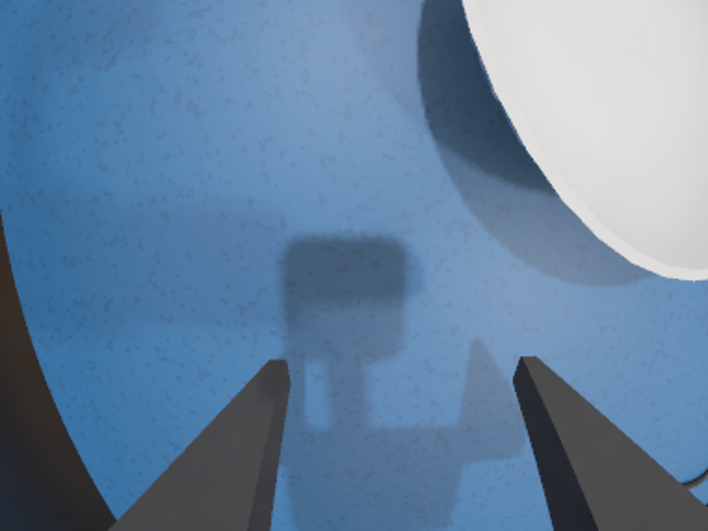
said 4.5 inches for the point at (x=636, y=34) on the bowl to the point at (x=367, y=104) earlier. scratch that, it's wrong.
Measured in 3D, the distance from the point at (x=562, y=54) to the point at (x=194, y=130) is 4.8 inches.
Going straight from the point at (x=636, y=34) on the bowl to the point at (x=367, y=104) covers 4.1 inches.
